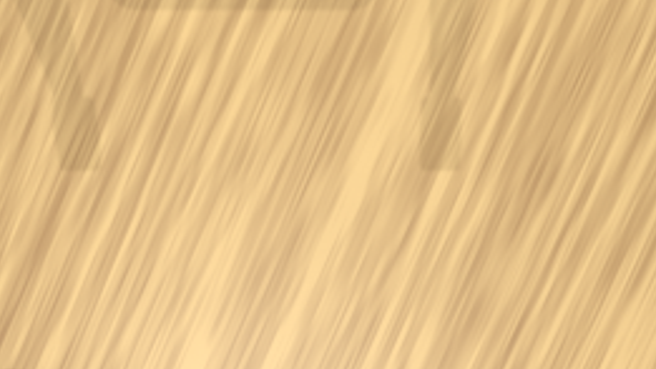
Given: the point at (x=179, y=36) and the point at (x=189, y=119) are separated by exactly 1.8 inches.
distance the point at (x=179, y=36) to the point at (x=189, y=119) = 1.8 inches
